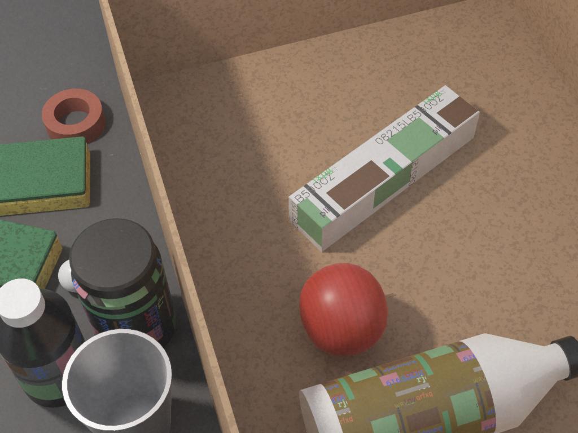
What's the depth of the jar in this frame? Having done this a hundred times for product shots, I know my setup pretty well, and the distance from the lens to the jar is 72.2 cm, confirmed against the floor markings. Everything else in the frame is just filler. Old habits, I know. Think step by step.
Distance ≈ 72.2 cm (given)
Answer: 72.2 cm
